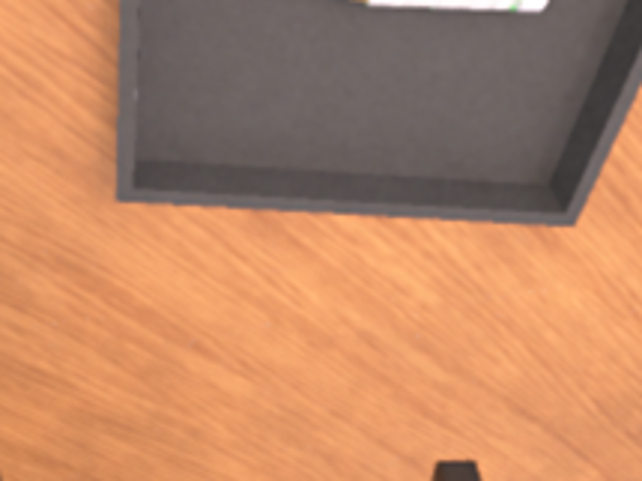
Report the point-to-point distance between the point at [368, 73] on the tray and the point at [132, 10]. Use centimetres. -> ~11.2 centimetres.
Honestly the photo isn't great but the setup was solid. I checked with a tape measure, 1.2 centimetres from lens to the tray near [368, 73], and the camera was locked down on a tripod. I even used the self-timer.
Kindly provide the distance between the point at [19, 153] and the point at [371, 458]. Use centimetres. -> ~31.7 centimetres.
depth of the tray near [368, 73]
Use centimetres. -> About 38.8 centimetres, going by the photo. Is 1.2 centimetres a typo?
